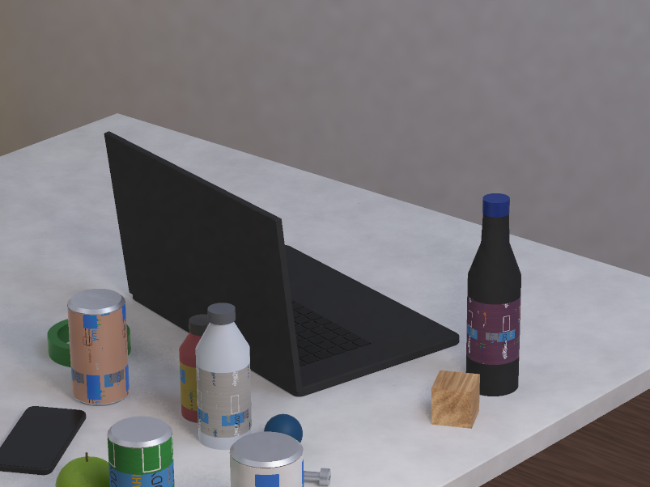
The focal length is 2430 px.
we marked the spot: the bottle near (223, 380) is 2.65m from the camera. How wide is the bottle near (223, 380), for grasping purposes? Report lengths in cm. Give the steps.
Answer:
Distance = 265.0 cm (given)
Opposite edges: (197, 376), (249, 375)
Size in the image = √((249 − 197)² + (376 − 375)²) = 52 px
Real size = distance × size in the image / focal length = 265.0 × 52 / 2430 = 5.7 cm
